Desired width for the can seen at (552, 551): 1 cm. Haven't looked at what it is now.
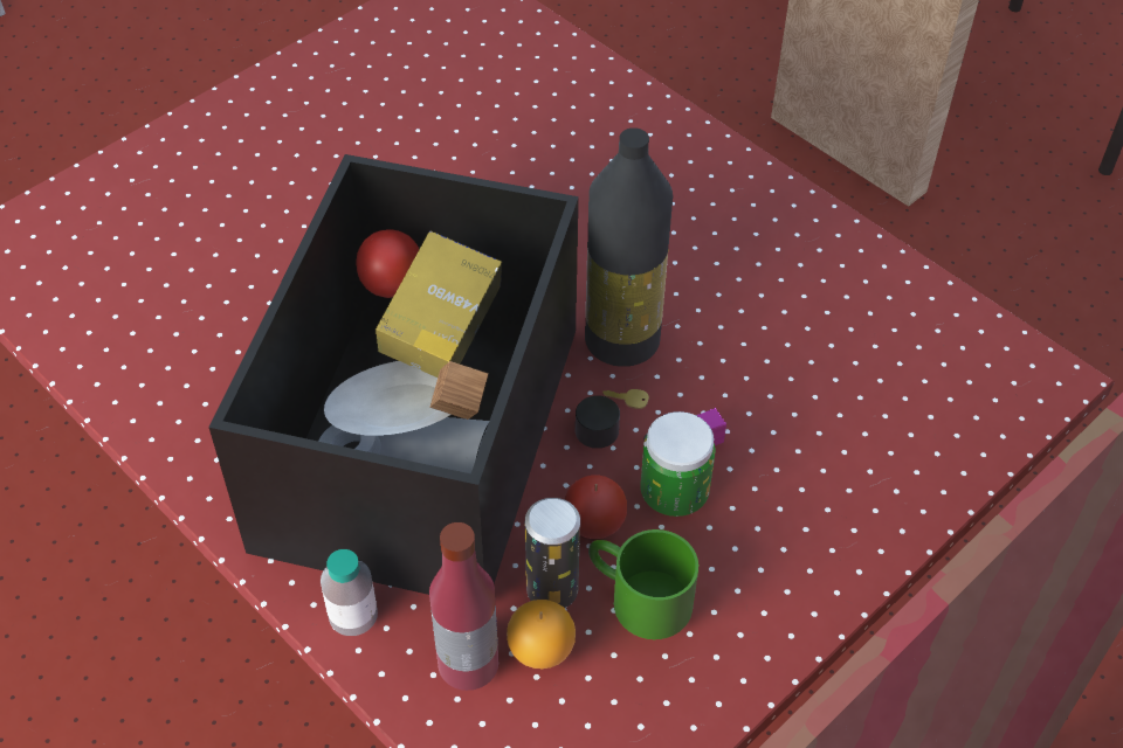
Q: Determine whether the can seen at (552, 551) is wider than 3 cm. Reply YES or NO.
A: YES.
